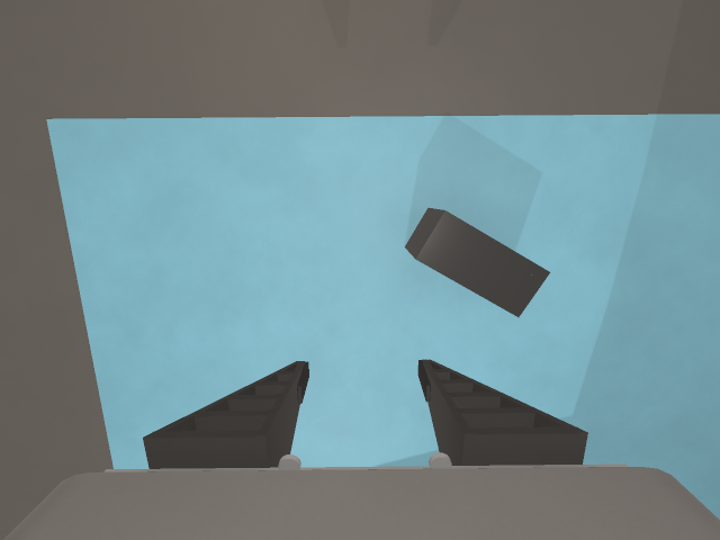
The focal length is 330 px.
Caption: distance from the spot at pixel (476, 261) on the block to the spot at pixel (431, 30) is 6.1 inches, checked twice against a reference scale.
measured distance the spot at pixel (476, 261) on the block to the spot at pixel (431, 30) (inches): 6.1
